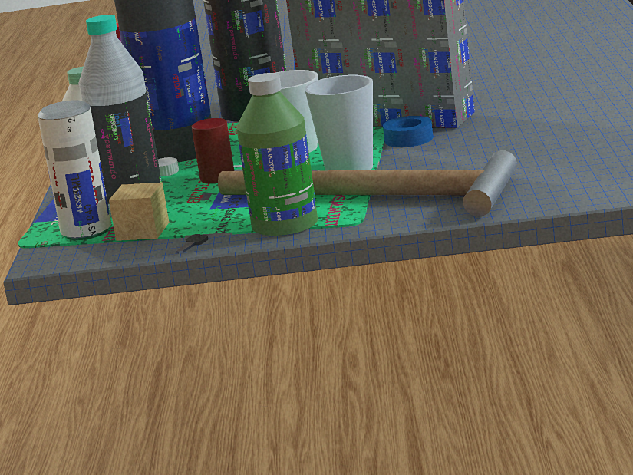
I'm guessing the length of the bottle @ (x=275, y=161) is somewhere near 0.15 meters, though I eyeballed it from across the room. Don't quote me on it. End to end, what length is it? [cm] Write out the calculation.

Depth ≈ 138.1 cm
Opposite edges: (263, 74), (286, 234)
Apparent size = √((286 − 263)² + (234 − 74)²) = 162 px
Focal length ≈ 1460 px
True size = depth × apparent size / focal length = 138.1 × 162 / 1460 = 15.3 cm
